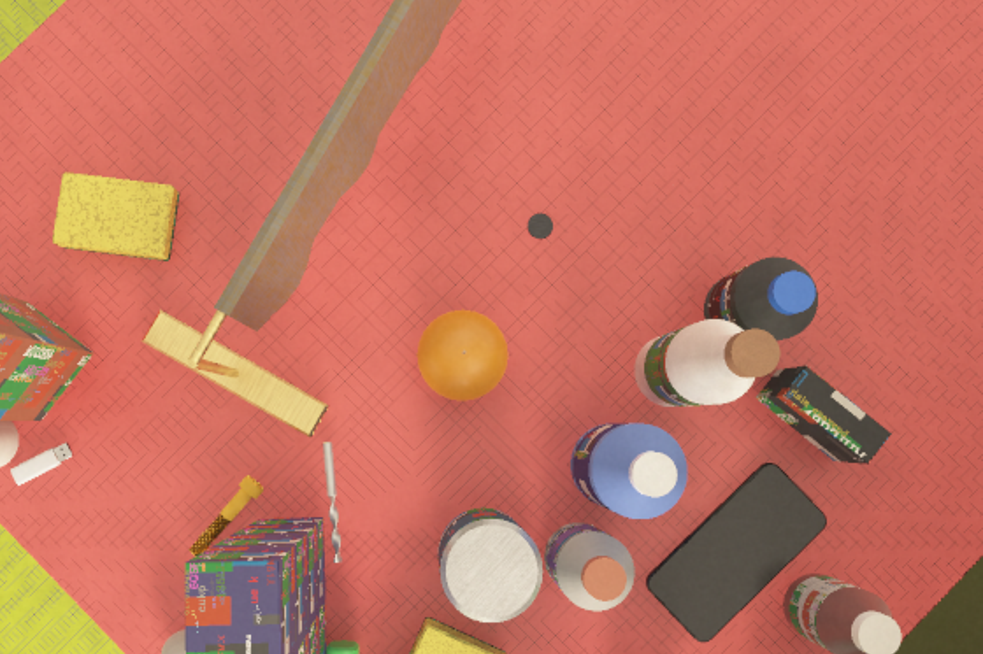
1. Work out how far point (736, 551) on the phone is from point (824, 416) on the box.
135 mm
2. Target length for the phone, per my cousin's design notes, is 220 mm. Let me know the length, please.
146 mm
